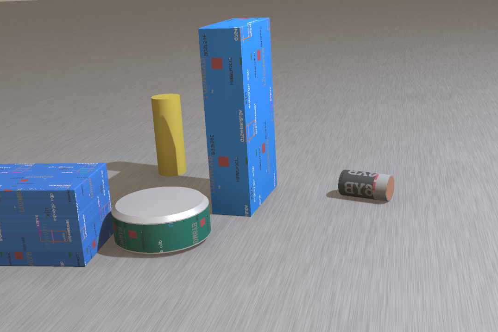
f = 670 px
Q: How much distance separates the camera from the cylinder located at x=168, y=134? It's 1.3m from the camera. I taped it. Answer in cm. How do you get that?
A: Distance from the camera = 130.0 cm (your figure)
So the depth is 130.0 cm.
